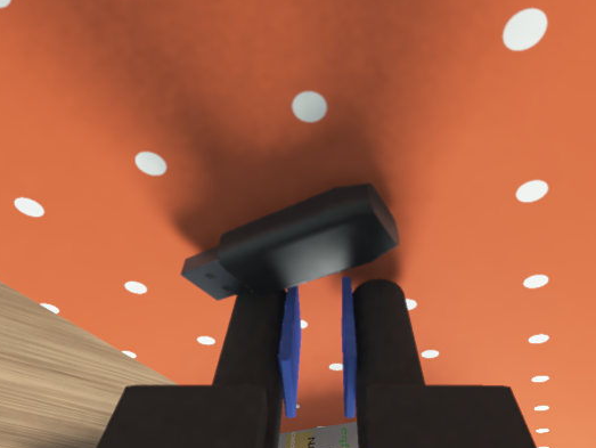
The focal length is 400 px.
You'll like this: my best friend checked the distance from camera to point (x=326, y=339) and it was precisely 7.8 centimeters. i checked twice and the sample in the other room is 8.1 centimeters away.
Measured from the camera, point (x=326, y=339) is 7.8 centimeters away.
